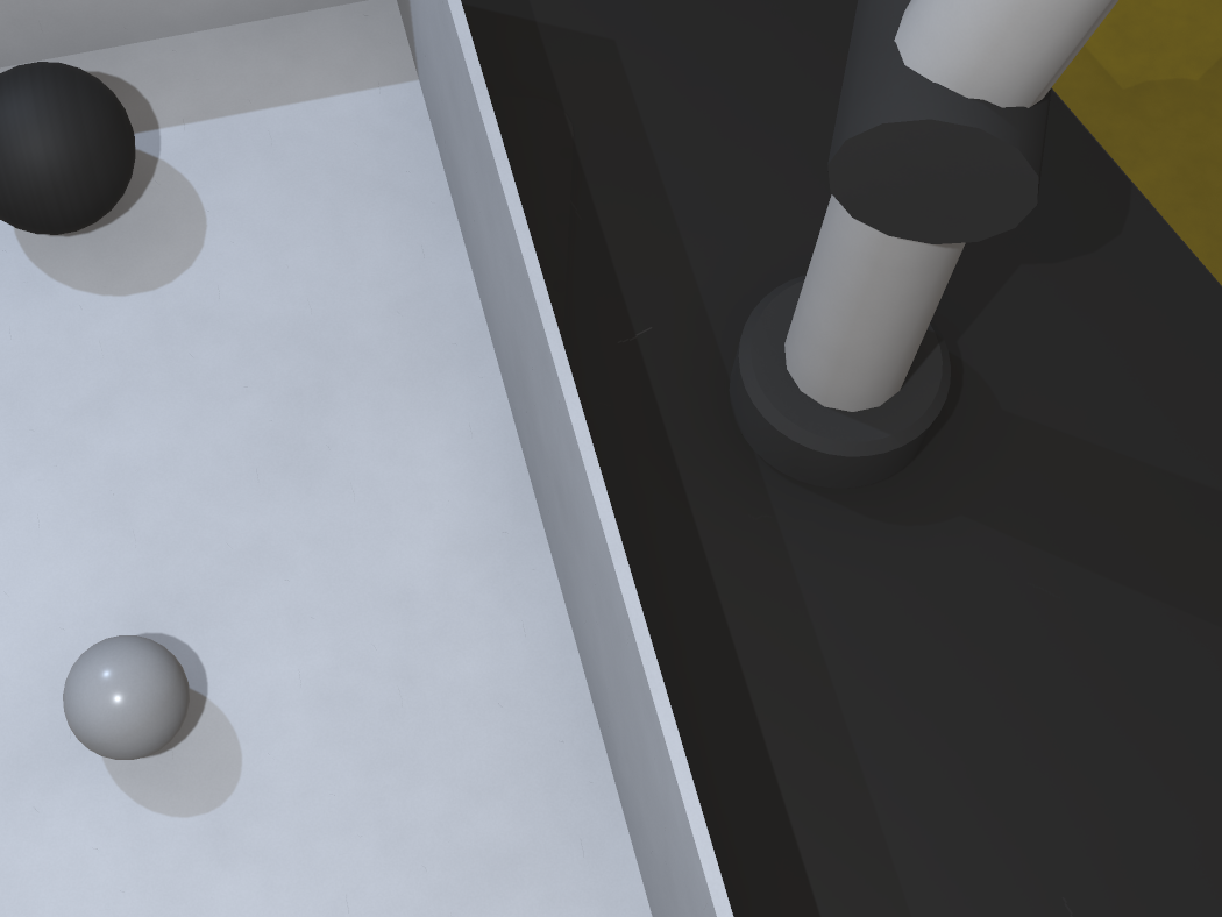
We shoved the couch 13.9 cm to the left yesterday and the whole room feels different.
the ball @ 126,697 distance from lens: 62.9 cm
